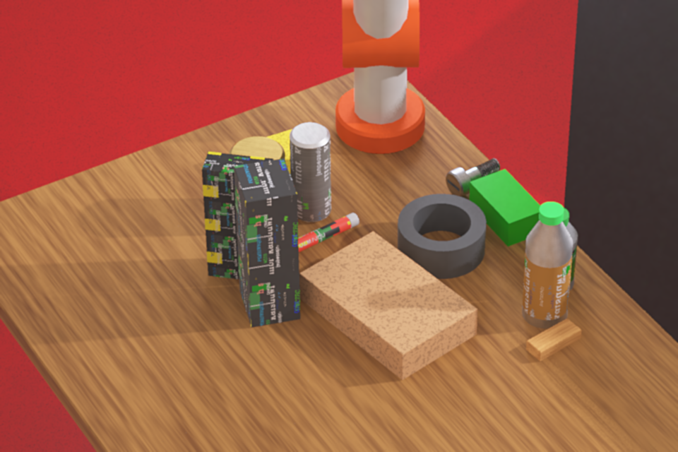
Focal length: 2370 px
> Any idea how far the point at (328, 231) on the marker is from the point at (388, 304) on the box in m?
0.19 m.
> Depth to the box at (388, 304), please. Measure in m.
2.97 m.
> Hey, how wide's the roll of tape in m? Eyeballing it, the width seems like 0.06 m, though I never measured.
0.11 m.
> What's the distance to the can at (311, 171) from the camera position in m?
3.1 m.
